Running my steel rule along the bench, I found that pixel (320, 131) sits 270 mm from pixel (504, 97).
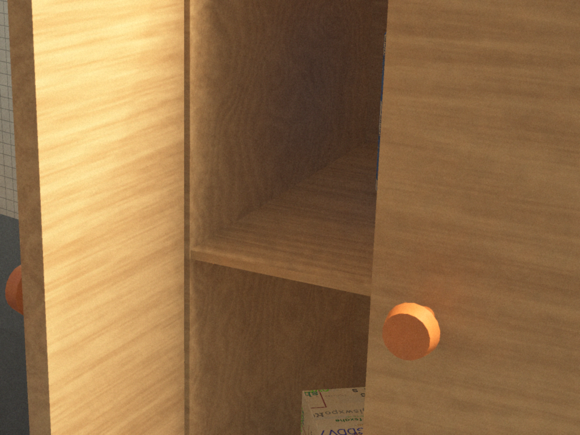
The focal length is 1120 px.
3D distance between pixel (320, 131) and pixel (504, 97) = 270 mm.
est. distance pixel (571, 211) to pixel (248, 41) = 226 mm.
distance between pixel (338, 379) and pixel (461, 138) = 401 mm.
